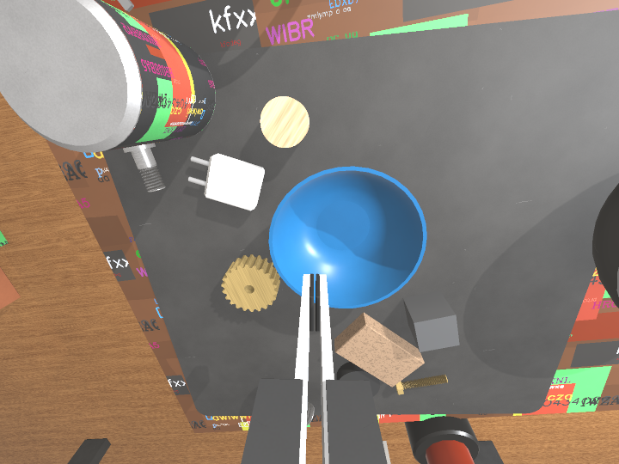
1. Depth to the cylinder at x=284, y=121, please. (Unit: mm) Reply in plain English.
Approximately 213 mm.
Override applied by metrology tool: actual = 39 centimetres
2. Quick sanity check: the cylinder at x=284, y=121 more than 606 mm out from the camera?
no
